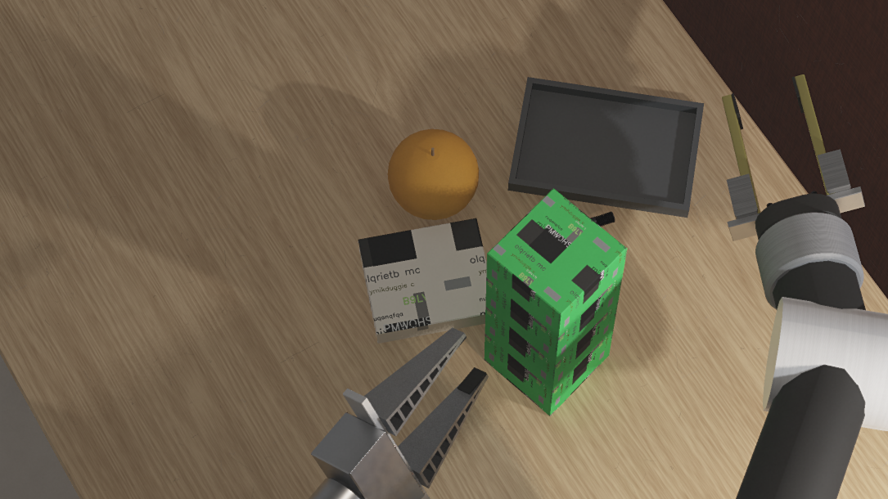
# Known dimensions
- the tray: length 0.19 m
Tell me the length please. 0.19 m.
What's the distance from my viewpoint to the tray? 2.19 m.
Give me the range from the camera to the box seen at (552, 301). 1.83 m.
